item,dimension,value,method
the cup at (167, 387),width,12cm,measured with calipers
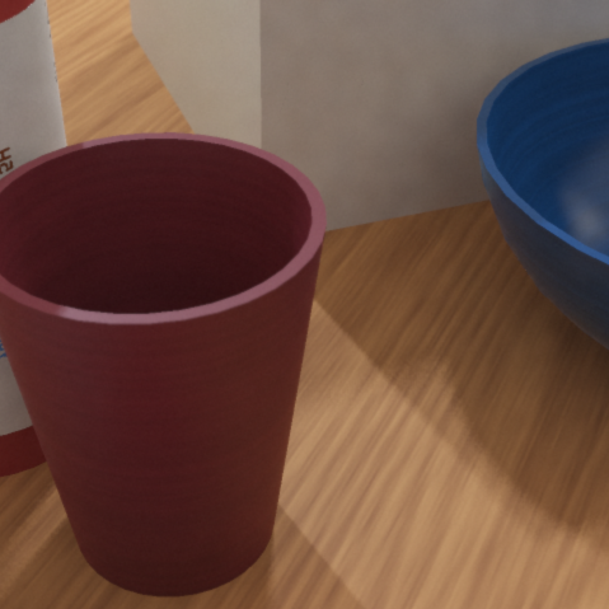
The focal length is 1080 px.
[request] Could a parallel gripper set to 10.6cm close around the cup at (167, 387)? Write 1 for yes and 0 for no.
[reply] 0
